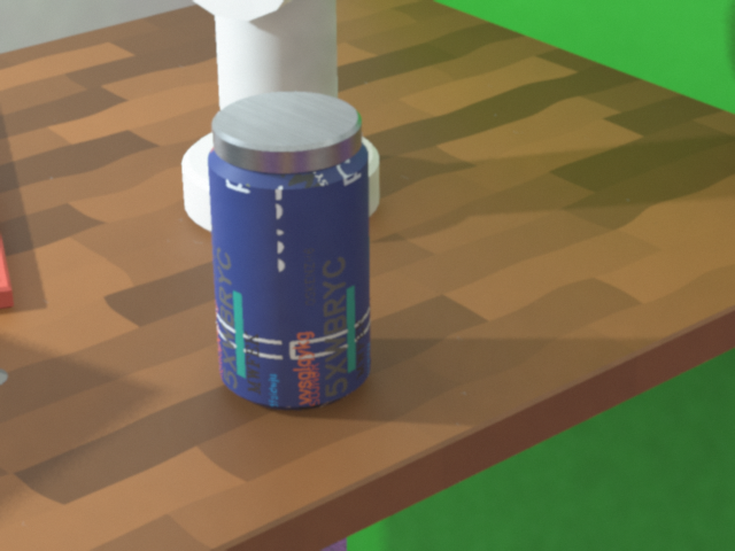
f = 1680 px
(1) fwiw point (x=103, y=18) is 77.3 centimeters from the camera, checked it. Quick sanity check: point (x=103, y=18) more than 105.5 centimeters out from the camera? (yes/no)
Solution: No
